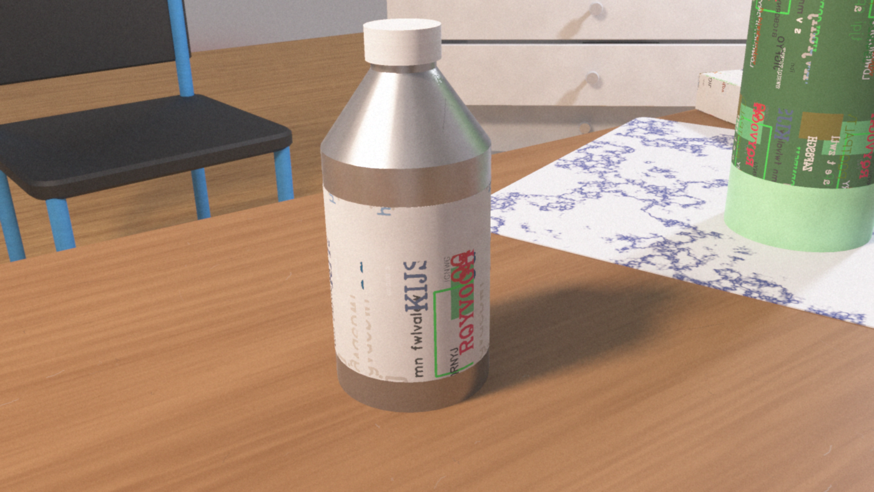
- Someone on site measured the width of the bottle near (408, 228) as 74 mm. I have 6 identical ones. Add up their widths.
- 444 mm
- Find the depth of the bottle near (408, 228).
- 350 mm
